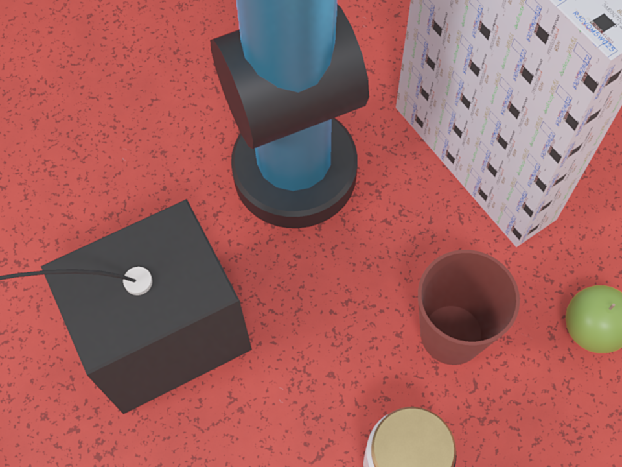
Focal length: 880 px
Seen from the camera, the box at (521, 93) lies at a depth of 689 millimeters.
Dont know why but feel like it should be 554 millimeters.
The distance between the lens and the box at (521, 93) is 689 millimeters.
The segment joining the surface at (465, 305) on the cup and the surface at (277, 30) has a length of 338 millimeters.
